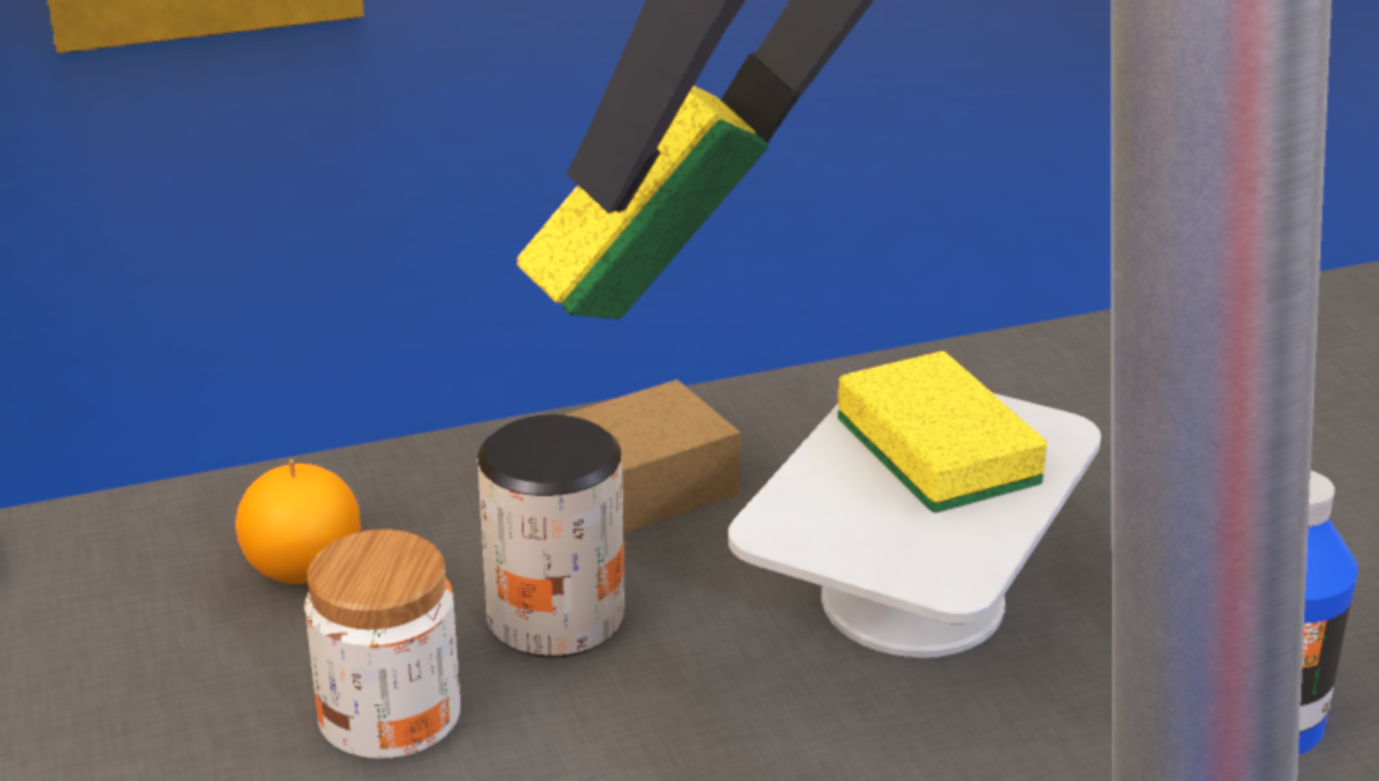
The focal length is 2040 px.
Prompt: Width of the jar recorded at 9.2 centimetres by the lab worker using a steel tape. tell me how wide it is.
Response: 9.2 centimetres.

